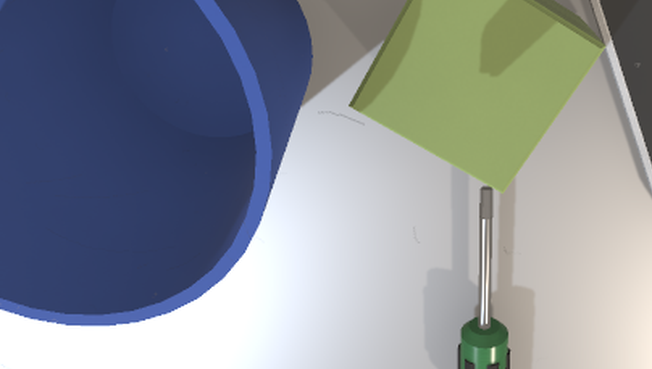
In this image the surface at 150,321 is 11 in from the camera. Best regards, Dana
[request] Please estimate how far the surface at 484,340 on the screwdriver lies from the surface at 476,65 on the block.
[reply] 4.6 in
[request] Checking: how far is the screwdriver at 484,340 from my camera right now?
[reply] 8.8 in
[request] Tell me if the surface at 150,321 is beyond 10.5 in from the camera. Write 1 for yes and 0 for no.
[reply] 1
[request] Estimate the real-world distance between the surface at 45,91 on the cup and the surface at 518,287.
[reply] 6.8 in
